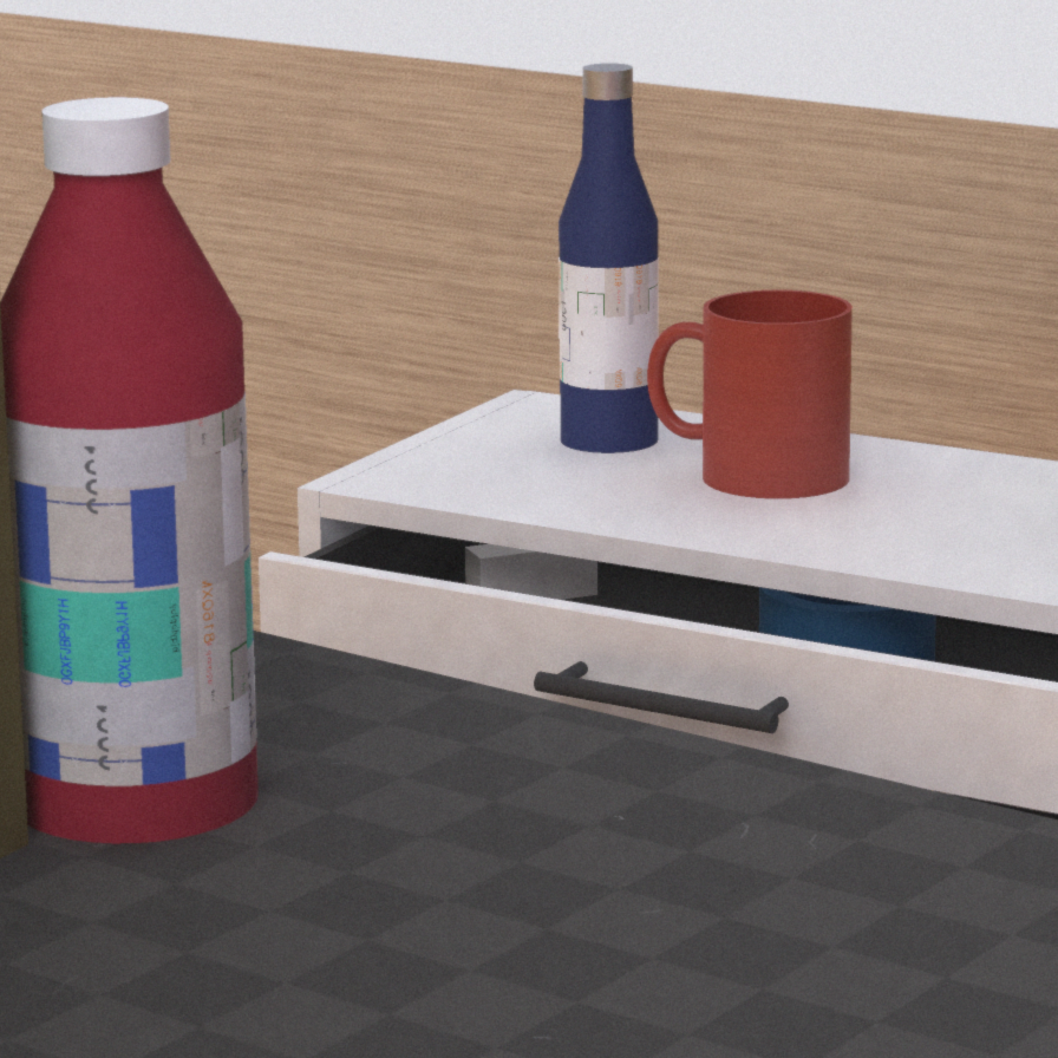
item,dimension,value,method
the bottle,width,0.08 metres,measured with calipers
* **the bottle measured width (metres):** 0.08
